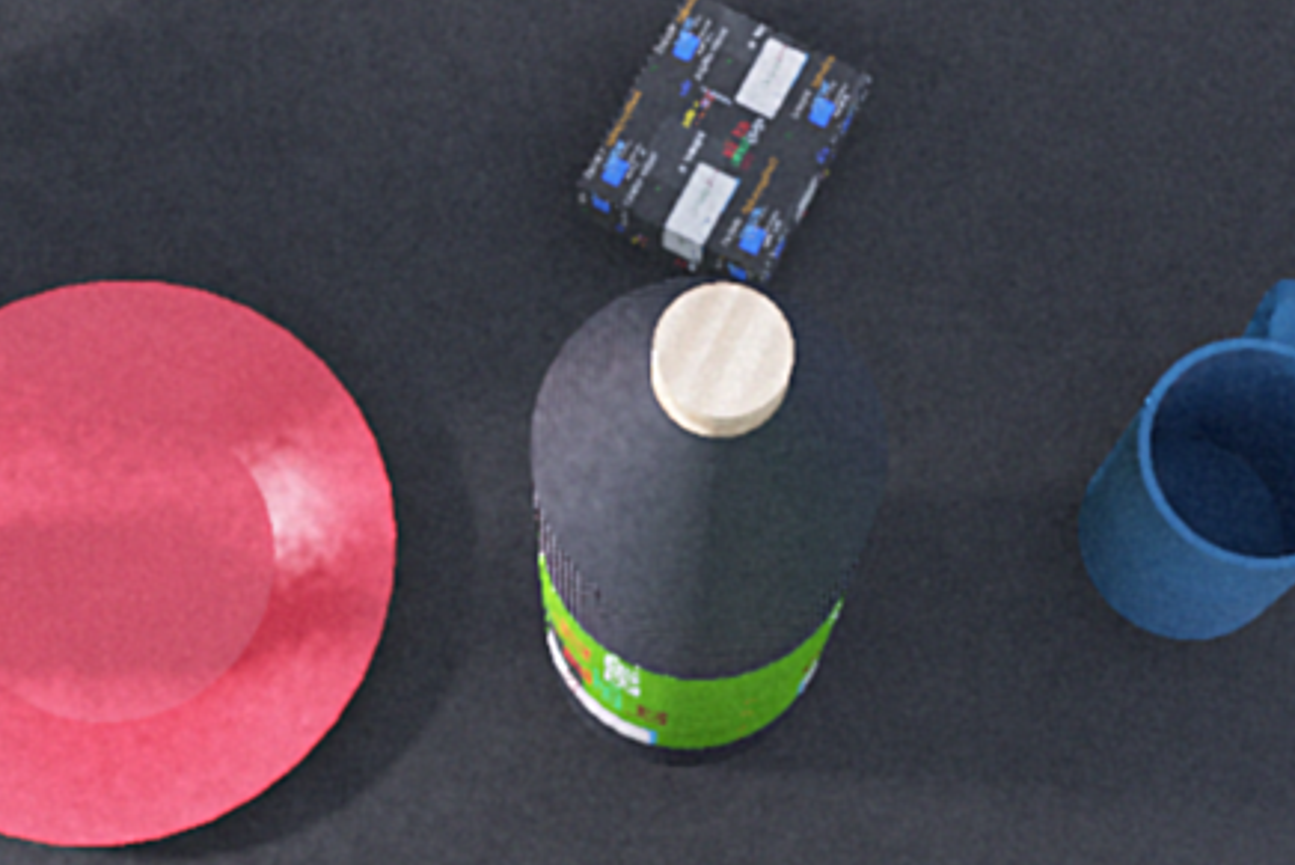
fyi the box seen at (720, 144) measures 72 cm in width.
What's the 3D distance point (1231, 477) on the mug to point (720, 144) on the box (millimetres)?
204 millimetres.

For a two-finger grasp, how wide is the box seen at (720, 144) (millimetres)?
Roughly 72 millimetres. The 72 cm figure must have the wrong number or unit.

